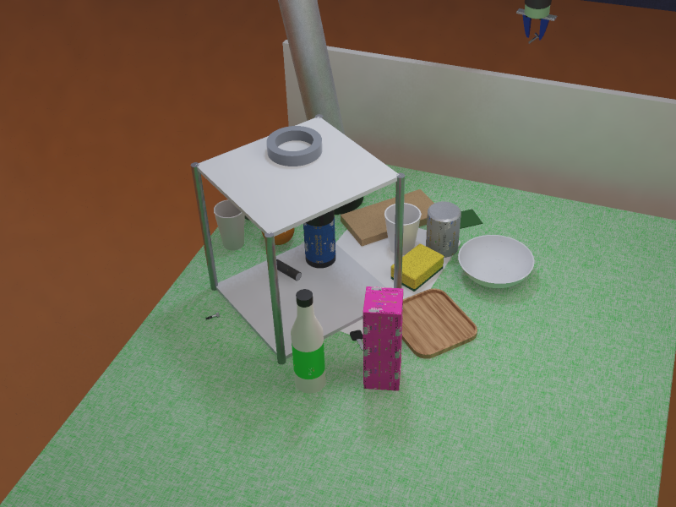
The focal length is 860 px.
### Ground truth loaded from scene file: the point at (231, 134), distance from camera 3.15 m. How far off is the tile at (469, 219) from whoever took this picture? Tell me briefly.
The camera is 1.84 m from the tile at (469, 219).

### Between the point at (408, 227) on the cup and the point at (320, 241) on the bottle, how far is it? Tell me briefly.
0.18 m

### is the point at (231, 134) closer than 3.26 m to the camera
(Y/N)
Y

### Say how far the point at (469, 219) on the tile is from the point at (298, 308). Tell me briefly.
Straight line: 0.6 m.

